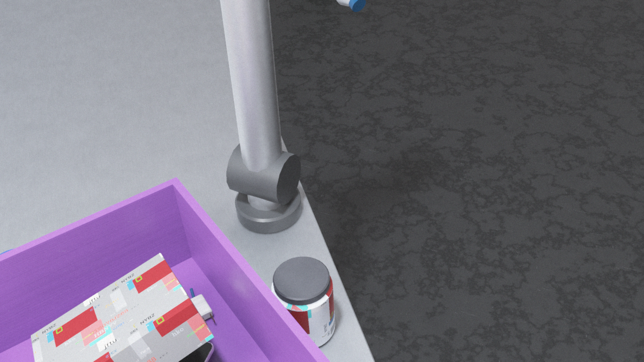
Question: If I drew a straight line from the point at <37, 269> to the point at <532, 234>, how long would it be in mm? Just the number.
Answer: 1731

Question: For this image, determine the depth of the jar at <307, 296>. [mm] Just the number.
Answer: 916

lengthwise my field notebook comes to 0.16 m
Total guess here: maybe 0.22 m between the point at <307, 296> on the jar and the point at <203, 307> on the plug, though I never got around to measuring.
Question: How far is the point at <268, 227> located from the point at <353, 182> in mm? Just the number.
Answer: 1379

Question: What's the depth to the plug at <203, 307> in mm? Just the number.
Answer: 1030

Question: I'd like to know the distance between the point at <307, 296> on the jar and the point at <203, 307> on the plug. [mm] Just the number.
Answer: 203

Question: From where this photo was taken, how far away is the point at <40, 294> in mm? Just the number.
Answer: 994

